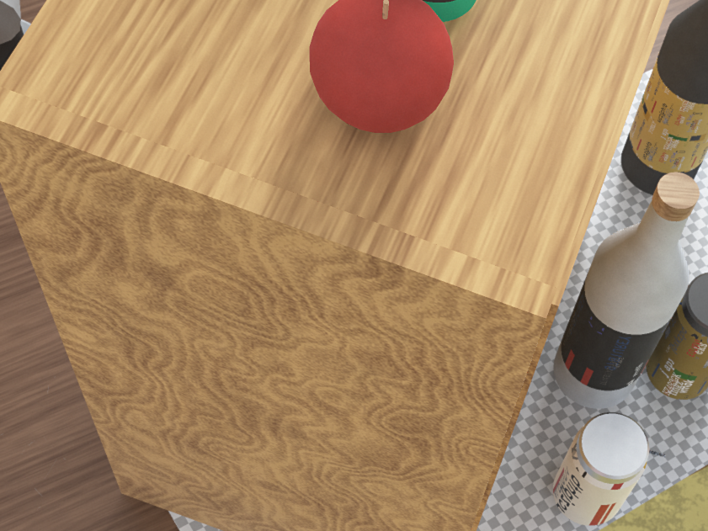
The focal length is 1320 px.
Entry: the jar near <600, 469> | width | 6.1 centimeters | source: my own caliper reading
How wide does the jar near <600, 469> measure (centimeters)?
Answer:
6.1
